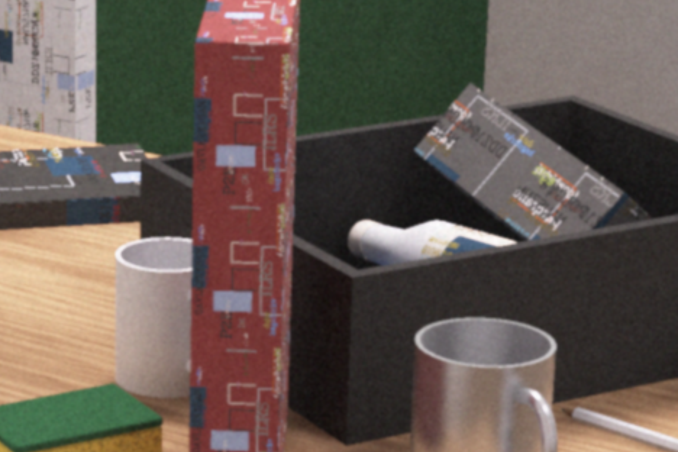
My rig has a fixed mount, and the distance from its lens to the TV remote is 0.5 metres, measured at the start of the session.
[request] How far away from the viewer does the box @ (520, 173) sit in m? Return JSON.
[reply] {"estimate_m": 1.85}
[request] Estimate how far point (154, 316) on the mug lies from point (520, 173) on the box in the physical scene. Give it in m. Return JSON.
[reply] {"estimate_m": 0.32}
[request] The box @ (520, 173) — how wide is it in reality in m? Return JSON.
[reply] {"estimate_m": 0.07}
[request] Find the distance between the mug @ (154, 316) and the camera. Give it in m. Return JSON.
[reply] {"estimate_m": 1.73}
